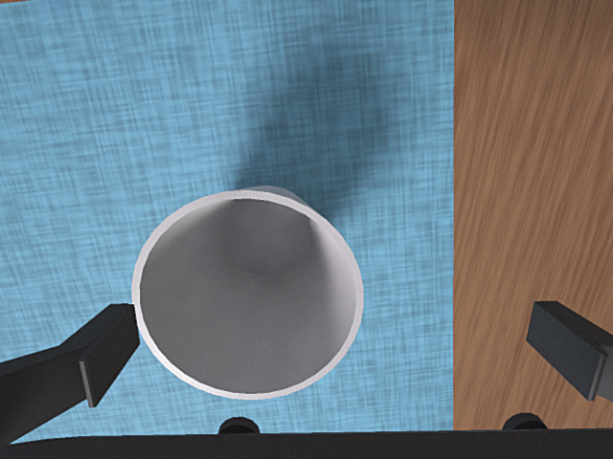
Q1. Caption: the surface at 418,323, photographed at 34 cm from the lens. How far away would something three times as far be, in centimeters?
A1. 102 cm.

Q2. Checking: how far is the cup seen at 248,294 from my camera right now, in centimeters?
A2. 28.6 cm.

